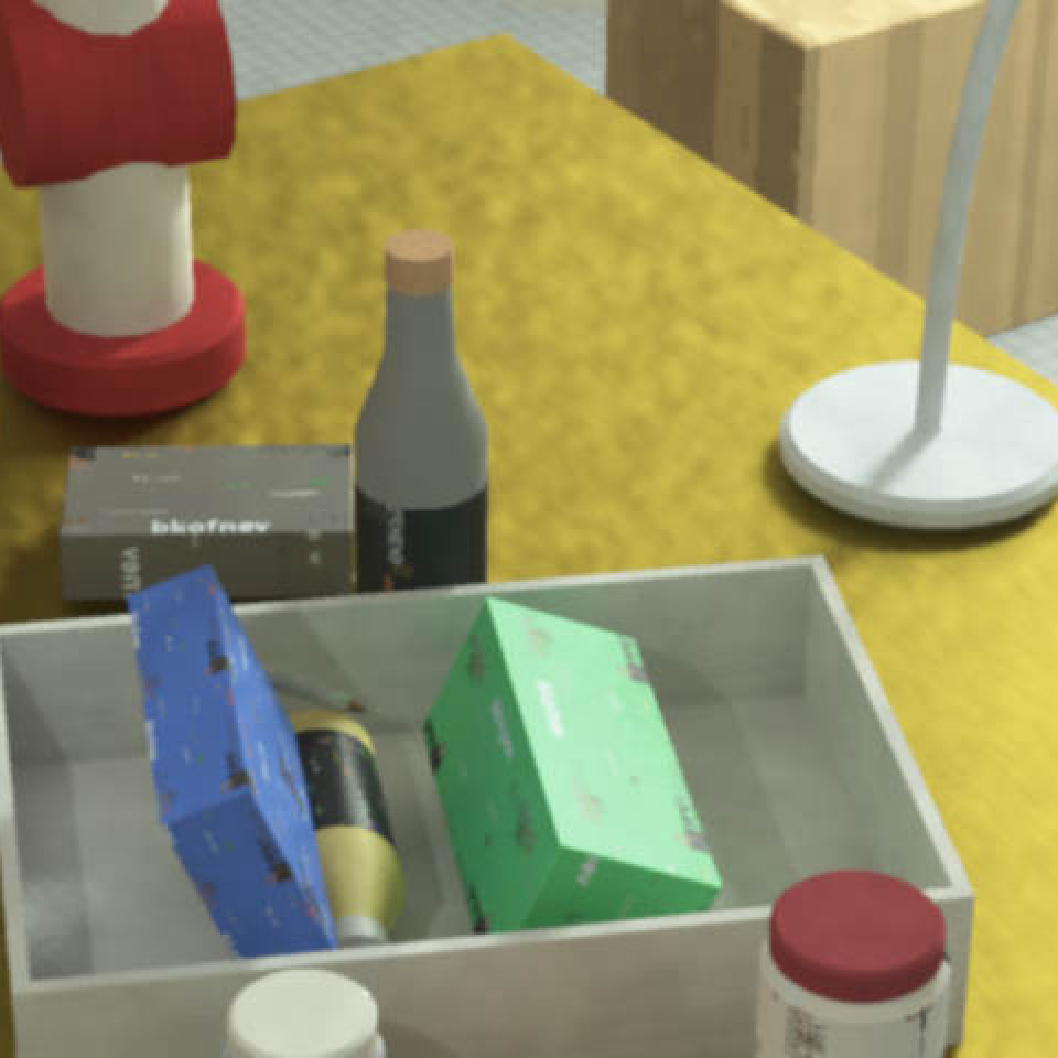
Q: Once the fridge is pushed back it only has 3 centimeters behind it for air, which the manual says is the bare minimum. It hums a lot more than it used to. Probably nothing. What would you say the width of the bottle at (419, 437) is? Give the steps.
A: Distance ≈ 165.5 cm
Opposite edges: (362, 412), (479, 412)
Span in pixels = 479 − 362 = 117 px
Focal length ≈ 3750 px
Physical span = distance × span in pixels / focal length = 165.5 × 117 / 3750 = 5.2 cm
